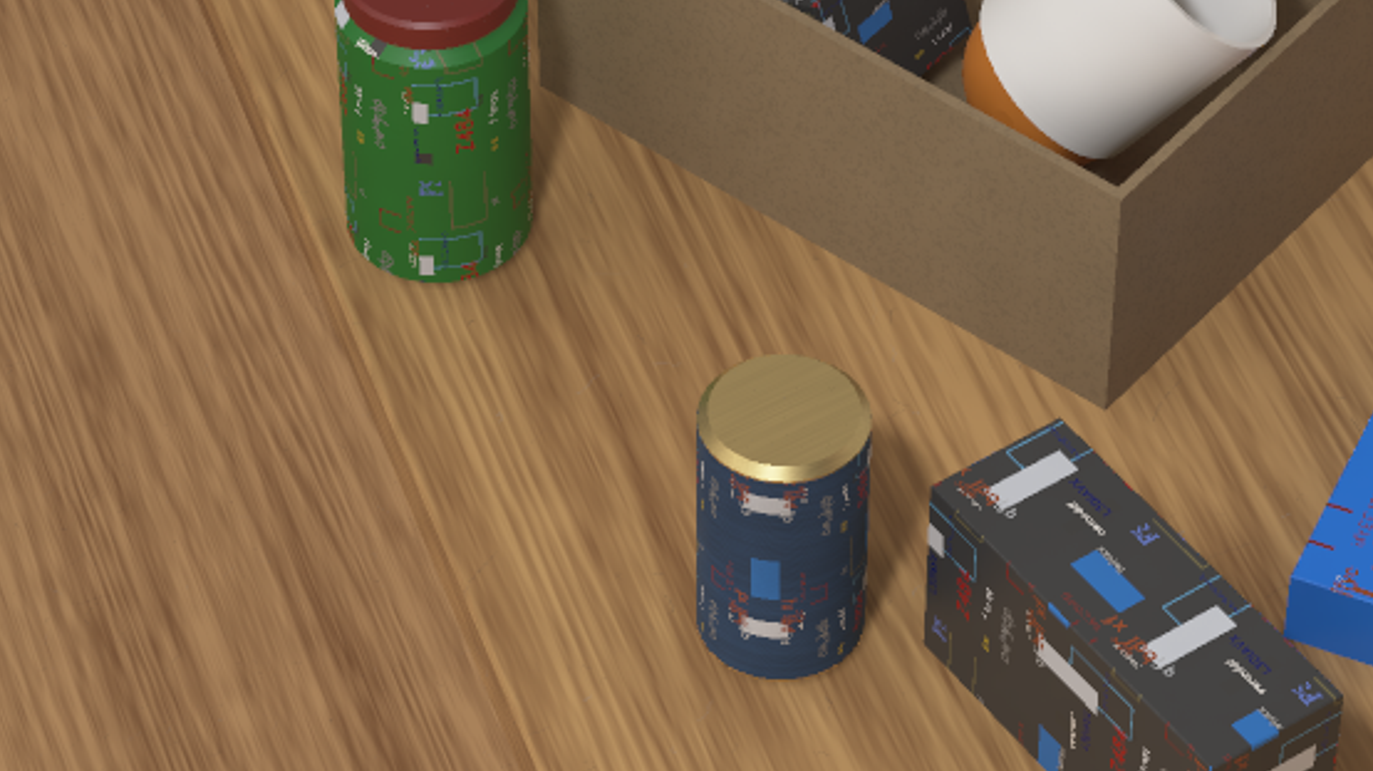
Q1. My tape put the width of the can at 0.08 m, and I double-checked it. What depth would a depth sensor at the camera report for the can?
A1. 2.81 m.

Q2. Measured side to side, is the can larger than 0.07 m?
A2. Yep.

